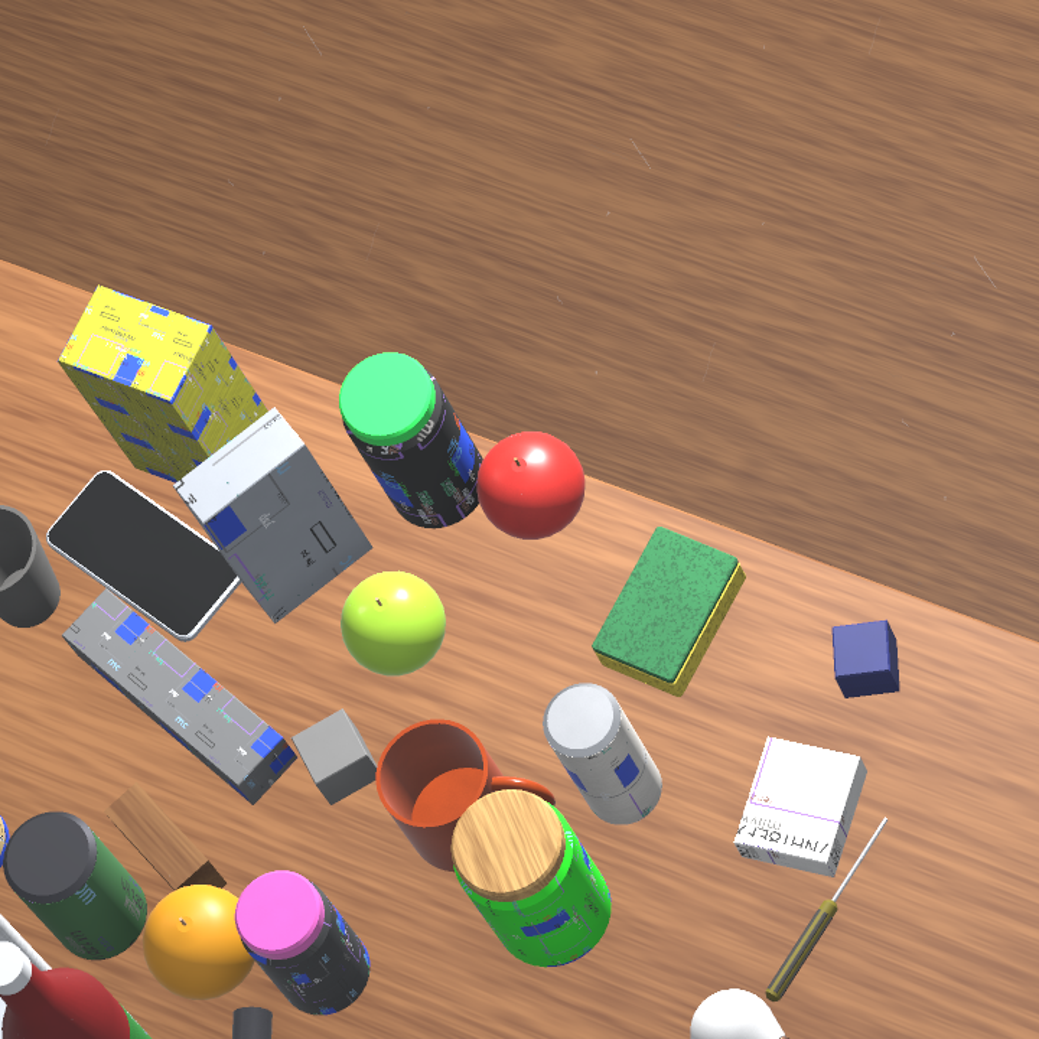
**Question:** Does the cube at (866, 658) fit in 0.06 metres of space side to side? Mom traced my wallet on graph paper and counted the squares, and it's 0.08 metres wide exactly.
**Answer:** Yes

